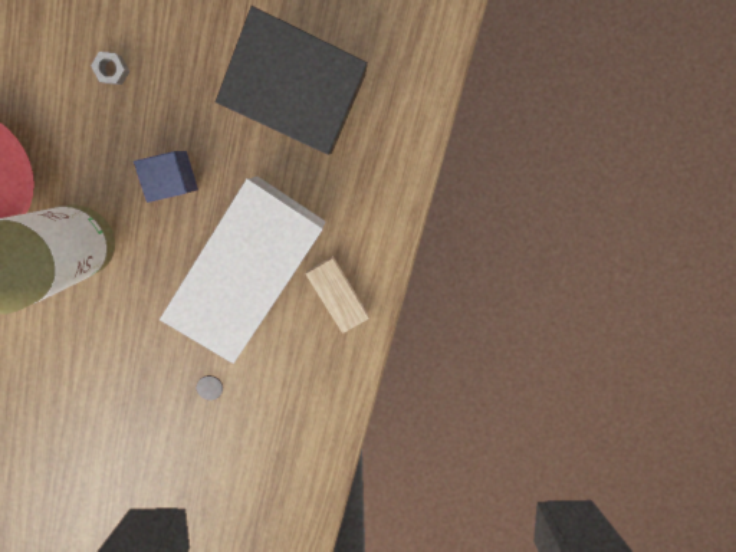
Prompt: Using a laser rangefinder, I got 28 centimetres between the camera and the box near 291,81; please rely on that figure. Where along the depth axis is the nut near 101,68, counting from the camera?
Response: 32.2 centimetres.

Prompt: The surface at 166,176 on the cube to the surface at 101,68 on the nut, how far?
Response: 7.9 centimetres.

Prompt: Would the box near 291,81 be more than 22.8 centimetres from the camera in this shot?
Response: Yes.

